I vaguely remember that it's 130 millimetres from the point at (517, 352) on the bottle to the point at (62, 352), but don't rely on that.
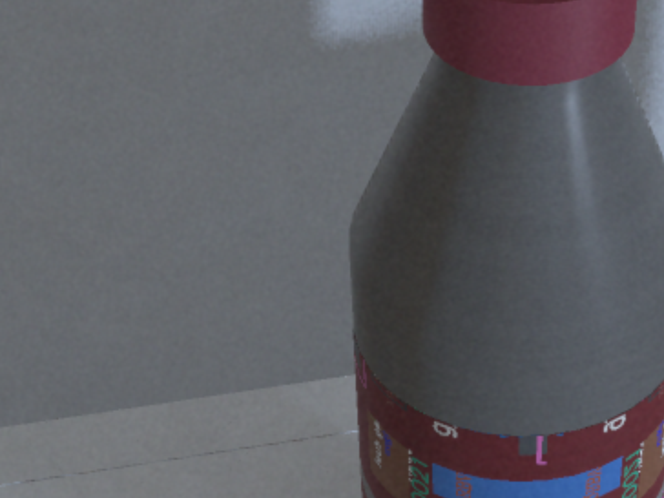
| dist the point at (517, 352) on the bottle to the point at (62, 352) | 513 millimetres |
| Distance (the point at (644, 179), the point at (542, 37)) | 34 millimetres |
